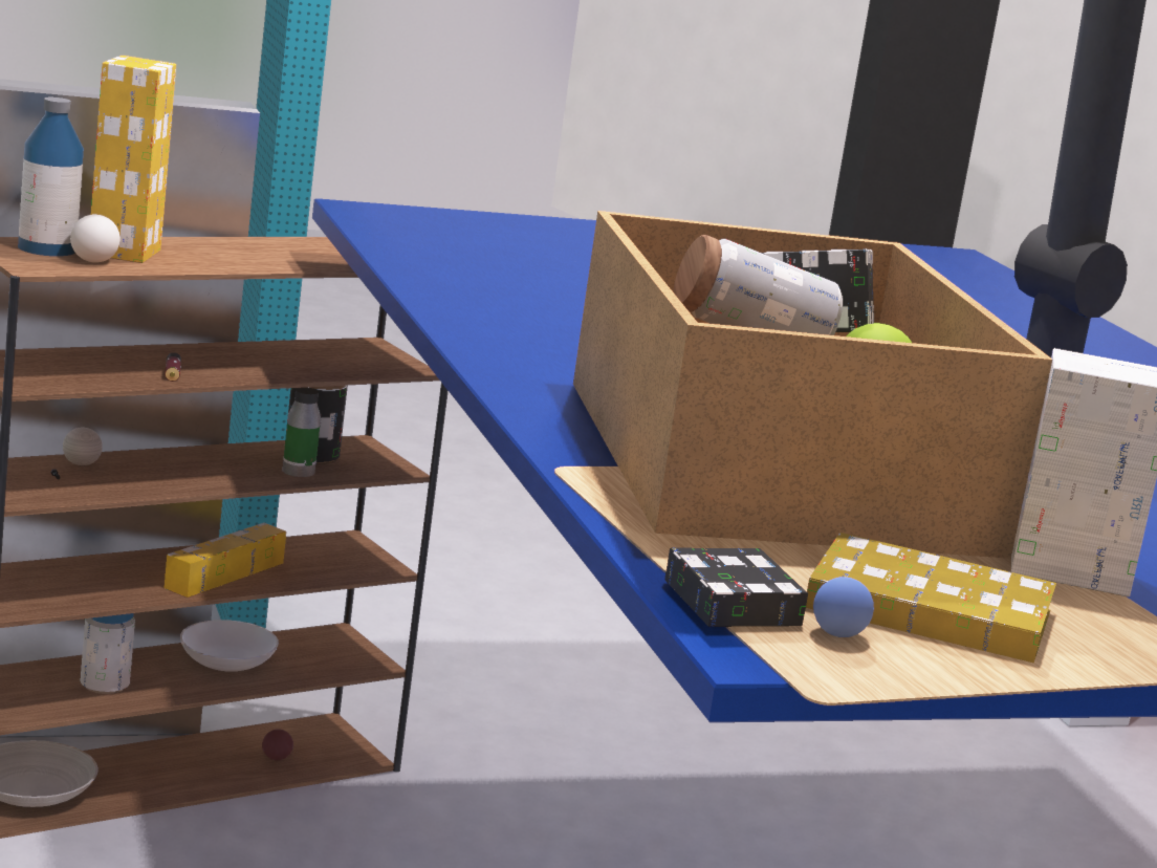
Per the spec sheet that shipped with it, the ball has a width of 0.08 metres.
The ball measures 0.08 metres across.
